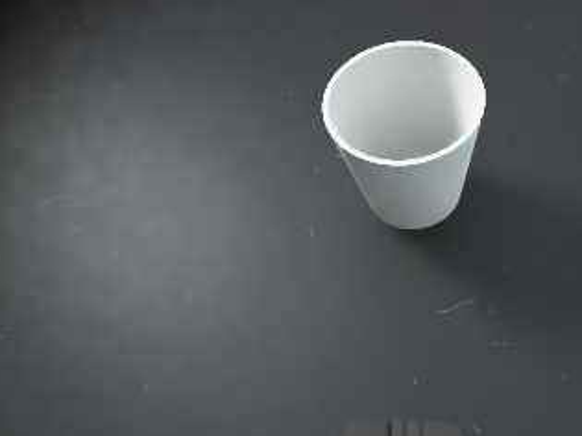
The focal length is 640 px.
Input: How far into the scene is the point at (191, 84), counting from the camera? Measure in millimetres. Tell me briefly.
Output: Looks like 519 mm.
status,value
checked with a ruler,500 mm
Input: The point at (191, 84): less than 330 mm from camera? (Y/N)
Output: N.
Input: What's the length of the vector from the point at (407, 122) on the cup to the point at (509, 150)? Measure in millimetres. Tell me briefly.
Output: It comes to 71 mm.
